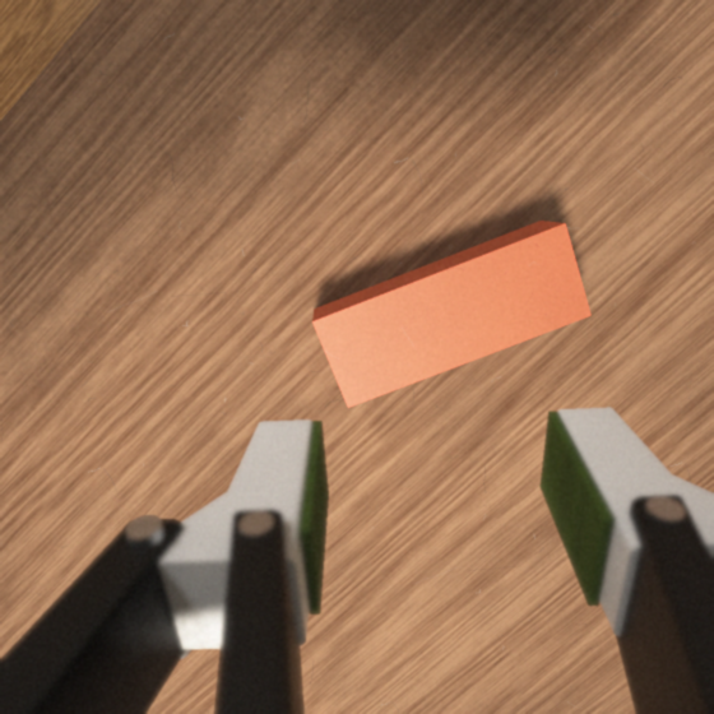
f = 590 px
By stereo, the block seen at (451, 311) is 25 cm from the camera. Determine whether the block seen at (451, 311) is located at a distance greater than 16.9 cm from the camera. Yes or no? yes
